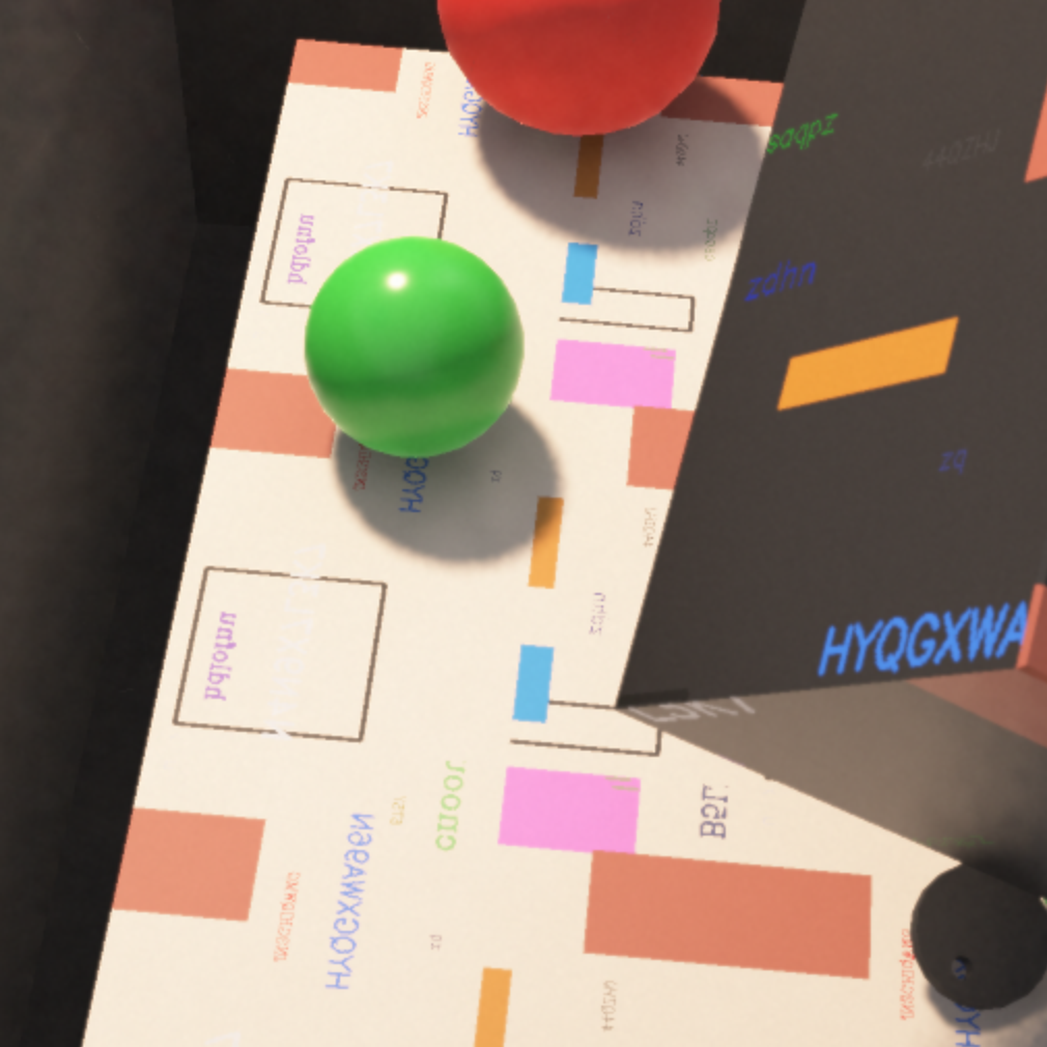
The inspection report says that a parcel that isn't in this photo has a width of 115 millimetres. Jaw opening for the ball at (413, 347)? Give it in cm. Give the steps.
Distance ≈ 59.6 cm
Edges: (305, 347), (523, 347)
Size in the image = 523 - 305 = 218 px
Focal length ≈ 3130 px
Actual size = distance · size in the image / focal length = 59.6 · 218 / 3130 = 4.2 cm
